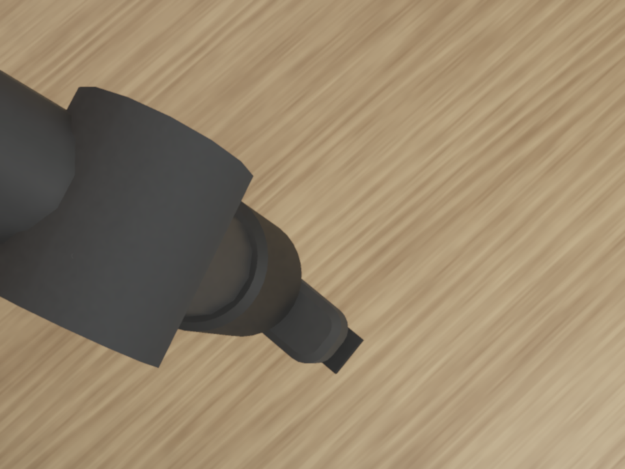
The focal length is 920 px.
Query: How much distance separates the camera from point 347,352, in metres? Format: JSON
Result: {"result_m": 0.403}
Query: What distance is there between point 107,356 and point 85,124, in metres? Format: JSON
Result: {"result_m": 0.403}
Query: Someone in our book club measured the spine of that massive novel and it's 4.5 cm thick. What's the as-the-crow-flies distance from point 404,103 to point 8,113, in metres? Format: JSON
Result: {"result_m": 0.443}
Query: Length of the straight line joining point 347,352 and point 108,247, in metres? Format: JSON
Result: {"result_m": 0.198}
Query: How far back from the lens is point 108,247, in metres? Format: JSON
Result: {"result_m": 0.222}
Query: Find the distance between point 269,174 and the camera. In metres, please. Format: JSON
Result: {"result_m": 0.632}
